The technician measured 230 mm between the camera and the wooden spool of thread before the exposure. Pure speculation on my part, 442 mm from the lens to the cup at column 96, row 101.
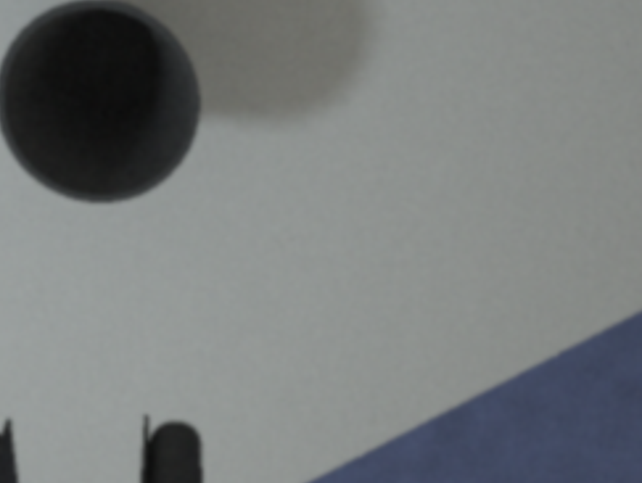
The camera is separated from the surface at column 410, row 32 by 410 mm.
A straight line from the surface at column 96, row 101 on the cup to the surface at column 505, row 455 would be 1080 mm long.
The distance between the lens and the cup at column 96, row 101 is 390 mm.
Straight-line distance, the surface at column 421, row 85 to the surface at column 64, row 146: 170 mm.
